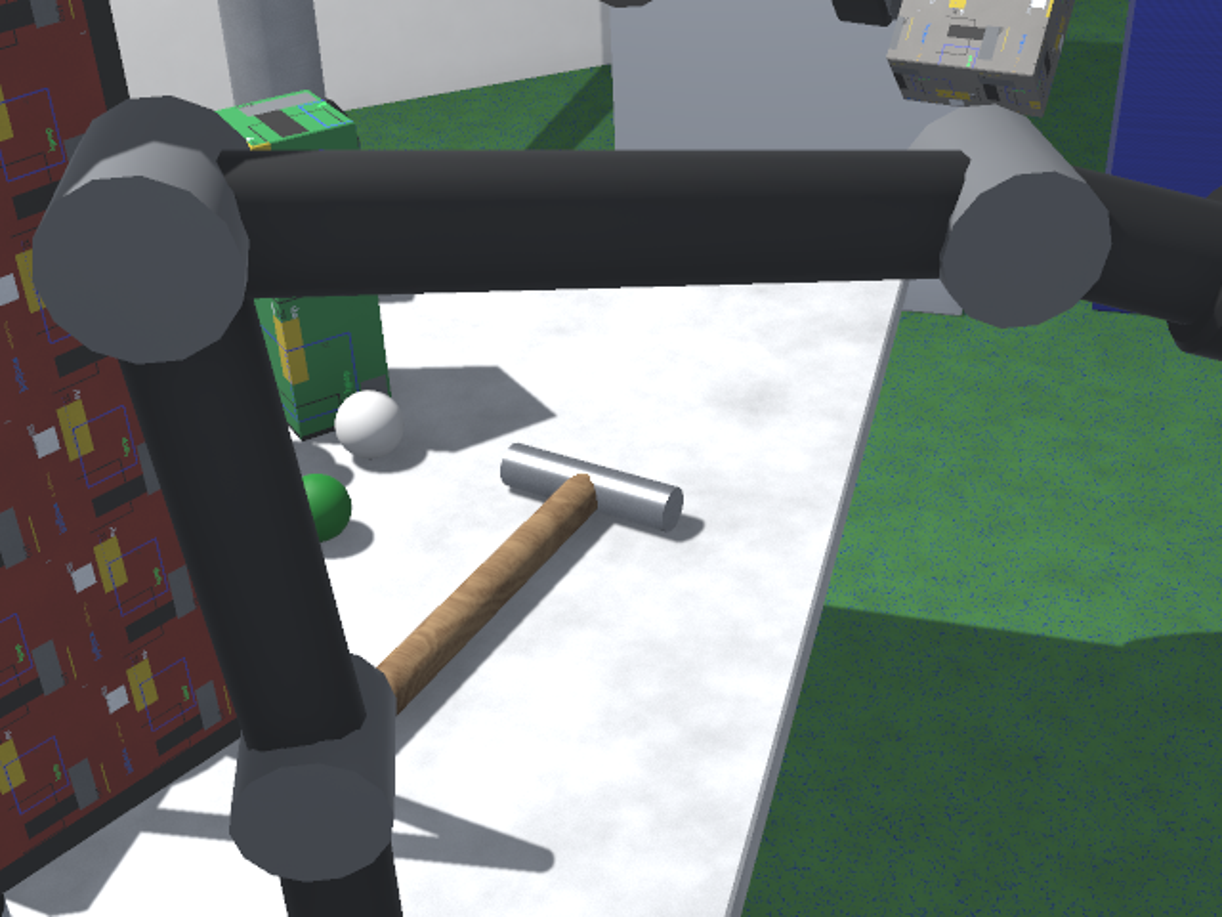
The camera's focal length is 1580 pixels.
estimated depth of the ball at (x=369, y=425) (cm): 96.5
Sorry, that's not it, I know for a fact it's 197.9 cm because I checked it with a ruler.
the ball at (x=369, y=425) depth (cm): 197.9
